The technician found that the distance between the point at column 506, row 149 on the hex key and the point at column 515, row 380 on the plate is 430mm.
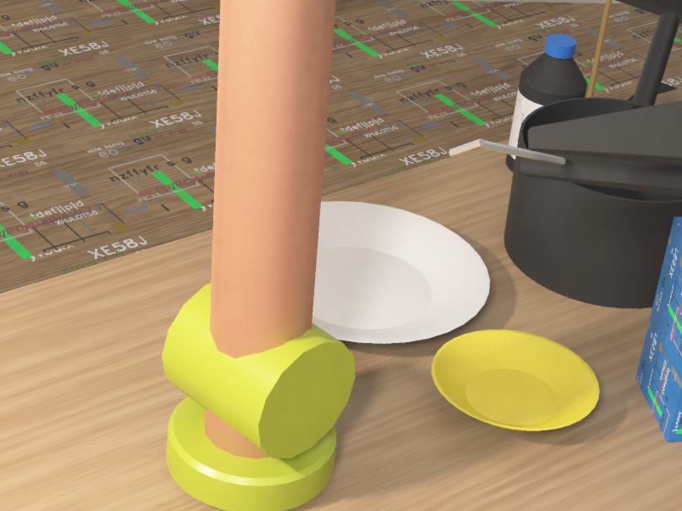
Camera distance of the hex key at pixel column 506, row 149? 1286mm
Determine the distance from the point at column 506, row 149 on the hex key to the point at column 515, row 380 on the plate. 430mm
